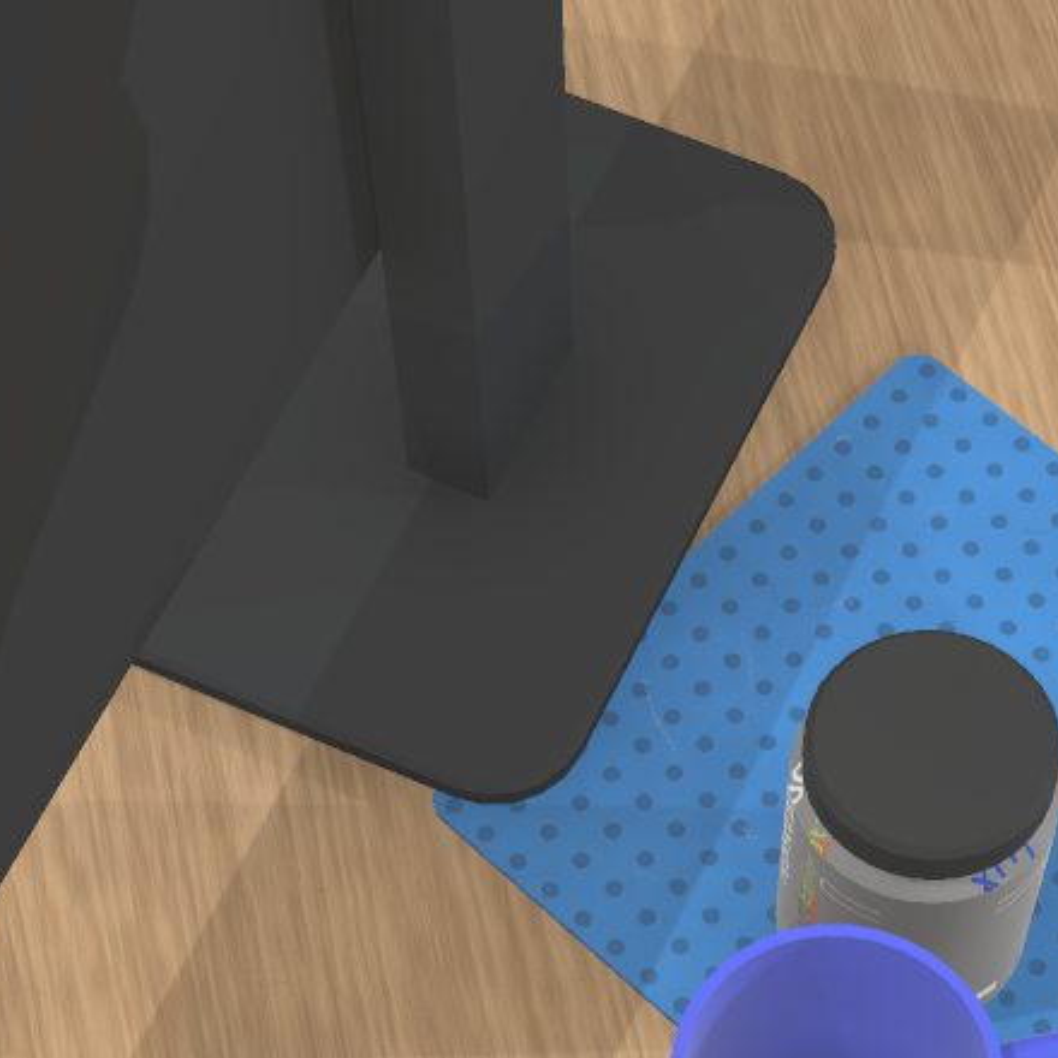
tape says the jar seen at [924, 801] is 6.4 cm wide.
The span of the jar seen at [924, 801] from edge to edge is 6.4 cm.
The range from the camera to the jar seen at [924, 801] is 73.6 cm.
